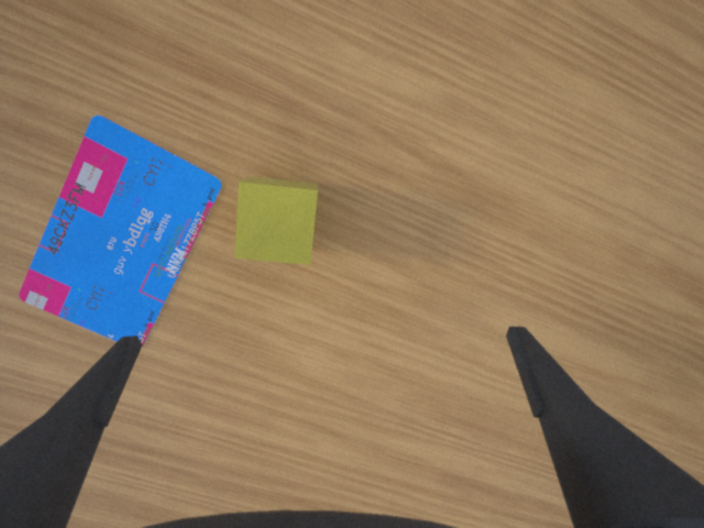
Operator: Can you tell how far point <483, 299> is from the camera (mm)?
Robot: 203
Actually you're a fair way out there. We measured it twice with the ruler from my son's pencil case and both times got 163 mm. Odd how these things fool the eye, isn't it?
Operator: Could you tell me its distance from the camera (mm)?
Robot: 163
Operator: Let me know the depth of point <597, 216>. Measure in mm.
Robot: 158
